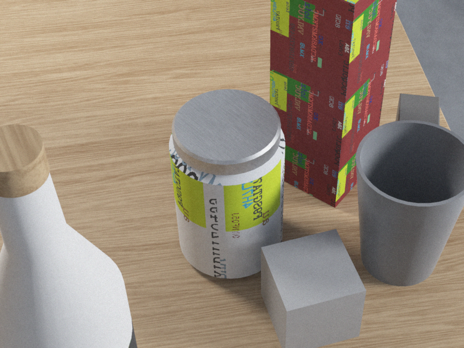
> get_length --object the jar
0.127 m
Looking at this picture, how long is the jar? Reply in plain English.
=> 0.127 m, going by the figure you gave.
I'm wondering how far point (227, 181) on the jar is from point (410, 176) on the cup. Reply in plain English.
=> I get 0.138 m.
